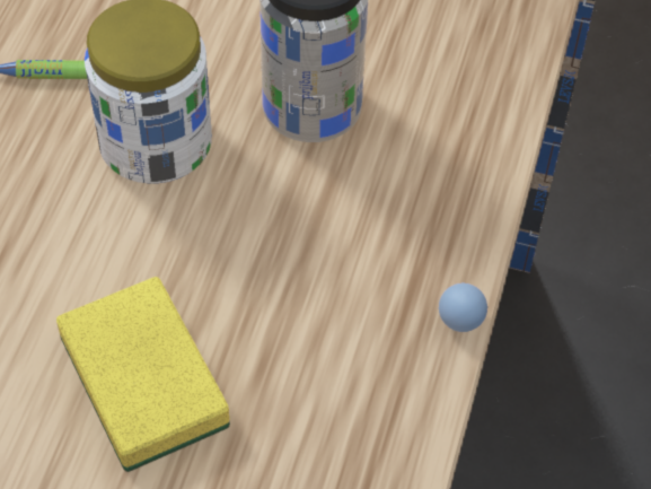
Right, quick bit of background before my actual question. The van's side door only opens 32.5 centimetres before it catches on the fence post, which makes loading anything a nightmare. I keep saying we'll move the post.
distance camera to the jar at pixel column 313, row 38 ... 98.5 centimetres.
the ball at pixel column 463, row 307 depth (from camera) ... 96.7 centimetres.
